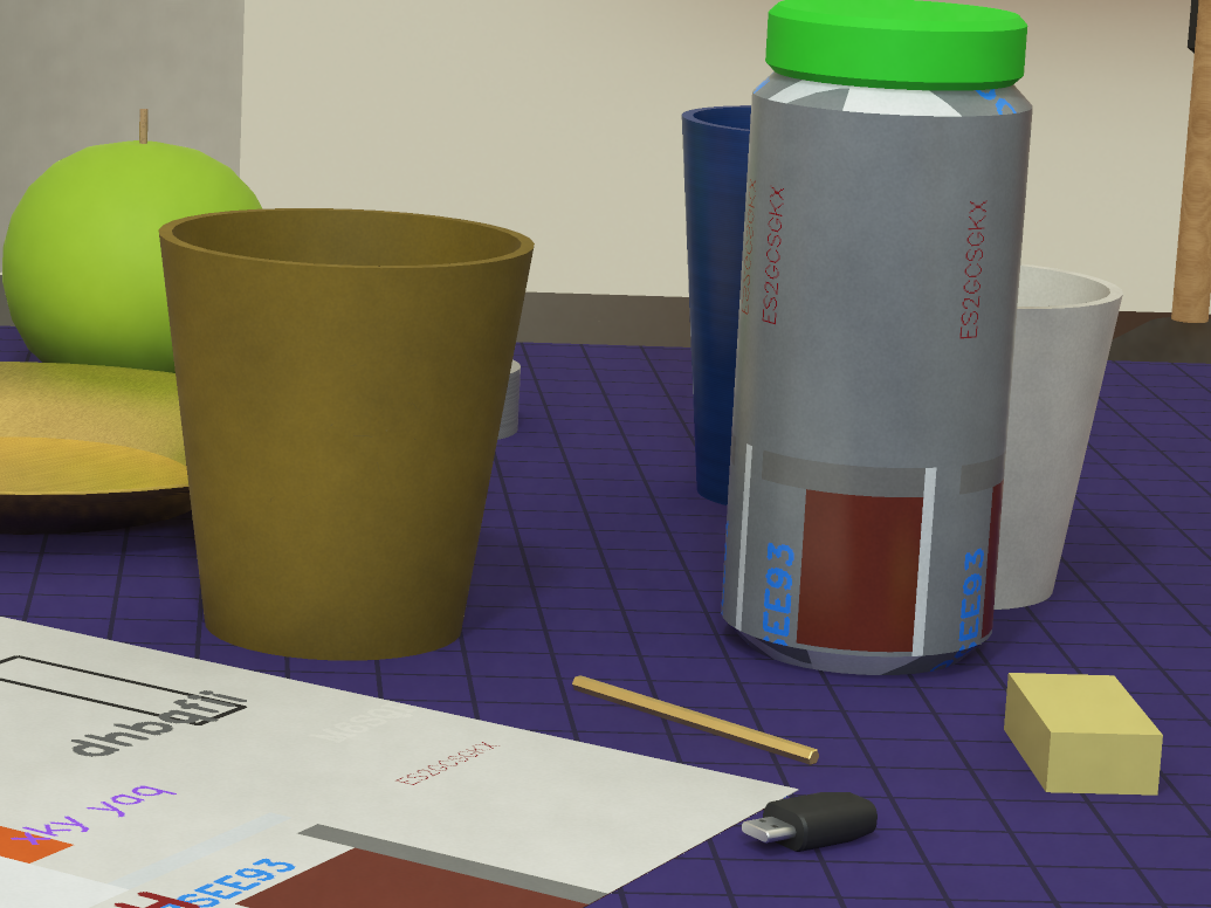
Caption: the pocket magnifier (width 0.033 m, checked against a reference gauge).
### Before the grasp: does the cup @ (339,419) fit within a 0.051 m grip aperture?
no

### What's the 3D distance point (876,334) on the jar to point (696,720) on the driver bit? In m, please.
0.096

